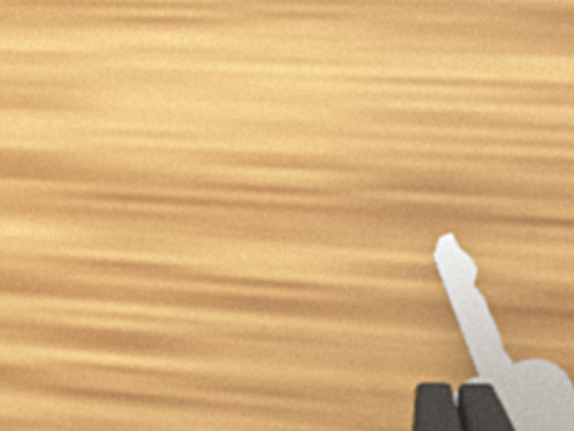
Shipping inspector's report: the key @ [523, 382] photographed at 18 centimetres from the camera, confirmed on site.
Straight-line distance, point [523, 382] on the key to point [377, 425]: 3.2 centimetres.
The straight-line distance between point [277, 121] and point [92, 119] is 4.7 centimetres.
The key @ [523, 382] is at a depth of 18 centimetres.
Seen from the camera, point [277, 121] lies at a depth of 20.9 centimetres.
